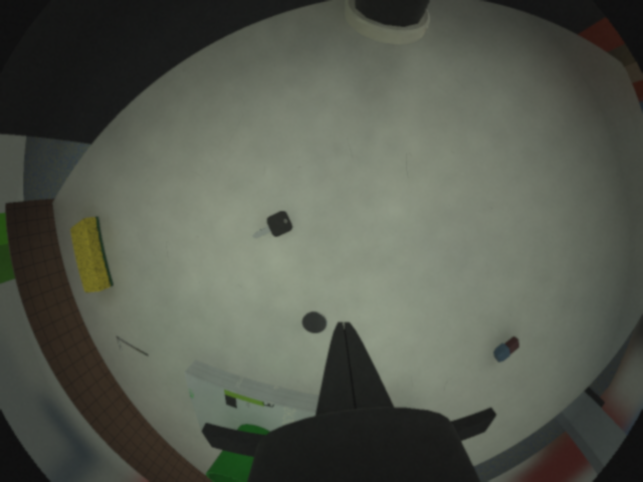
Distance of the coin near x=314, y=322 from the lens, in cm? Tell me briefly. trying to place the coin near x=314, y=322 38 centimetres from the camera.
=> Roughly 20.6 cm from the viewpoint.
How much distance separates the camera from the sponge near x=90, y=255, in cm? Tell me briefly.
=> 19.5 cm.
